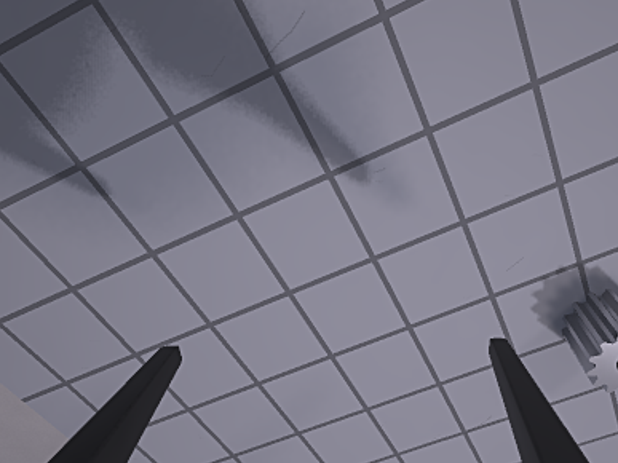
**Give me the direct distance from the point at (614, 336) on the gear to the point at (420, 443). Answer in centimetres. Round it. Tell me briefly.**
I'd say 10 centimetres.

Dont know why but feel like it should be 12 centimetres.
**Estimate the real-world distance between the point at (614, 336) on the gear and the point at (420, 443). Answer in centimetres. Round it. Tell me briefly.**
That's roughly 10 centimetres.

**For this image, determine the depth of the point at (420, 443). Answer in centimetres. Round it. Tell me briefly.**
19 centimetres.

